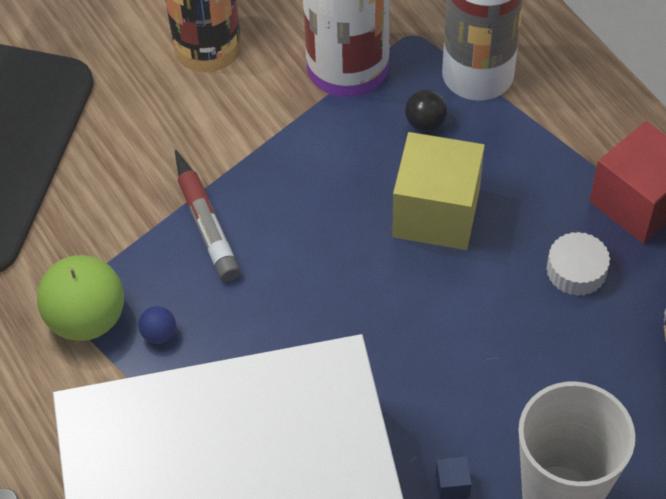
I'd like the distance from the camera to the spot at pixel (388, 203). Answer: Around 119.3 centimeters.
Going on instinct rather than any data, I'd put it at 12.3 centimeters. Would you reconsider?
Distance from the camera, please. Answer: Around 119.3 centimeters.
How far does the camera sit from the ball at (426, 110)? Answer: Around 120.5 centimeters.
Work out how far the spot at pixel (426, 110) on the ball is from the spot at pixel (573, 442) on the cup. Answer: Around 31 centimeters.
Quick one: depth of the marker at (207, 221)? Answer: Around 116.7 centimeters.
